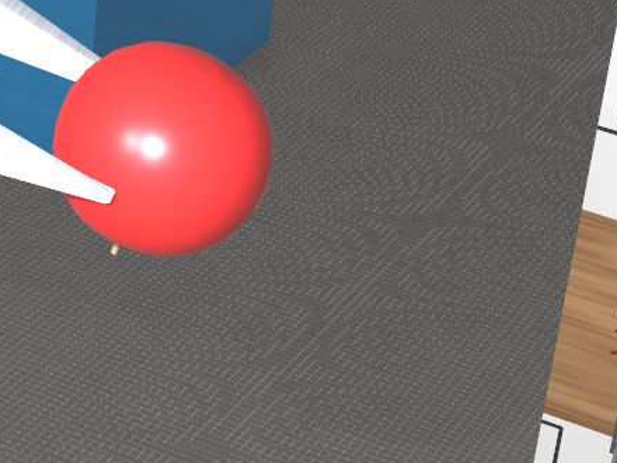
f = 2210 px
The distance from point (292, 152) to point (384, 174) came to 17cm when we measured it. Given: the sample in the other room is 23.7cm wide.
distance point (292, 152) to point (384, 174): 17cm.
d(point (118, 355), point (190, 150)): 226.6cm.
